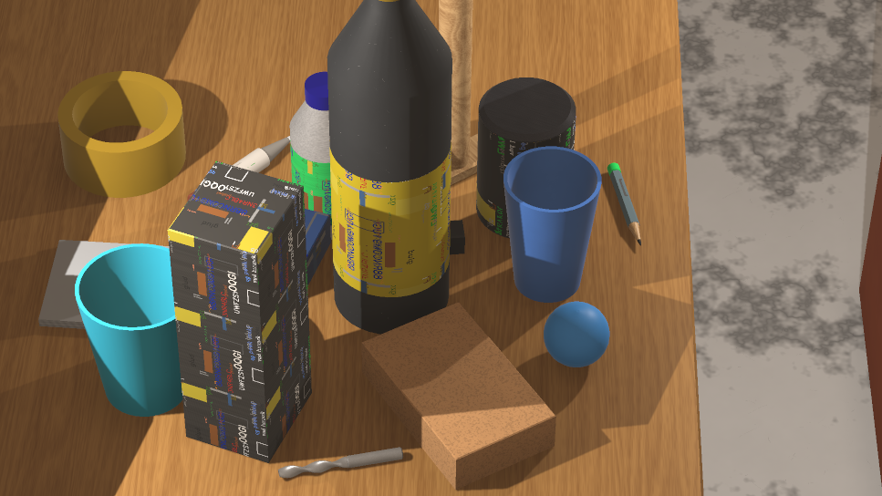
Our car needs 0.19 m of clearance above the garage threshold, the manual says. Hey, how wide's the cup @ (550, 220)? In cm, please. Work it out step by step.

Depth ≈ 197.1 cm
Edge pixels: (508, 224), (592, 224)
Span in the image = 592 - 508 = 84 px
Focal length ≈ 2660 px
Physical span = depth · span in the image / focal length = 197.1 · 84 / 2660 = 6.2 cm
